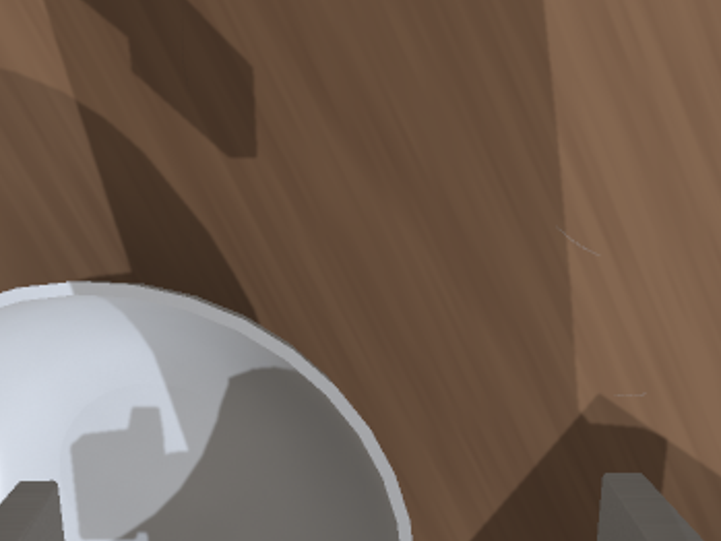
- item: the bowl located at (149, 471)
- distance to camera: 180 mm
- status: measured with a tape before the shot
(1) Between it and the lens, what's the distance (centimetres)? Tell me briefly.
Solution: Using the given value, 18 centimeters.
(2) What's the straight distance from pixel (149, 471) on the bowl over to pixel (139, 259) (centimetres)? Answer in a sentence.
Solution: I get 5.3 centimeters.
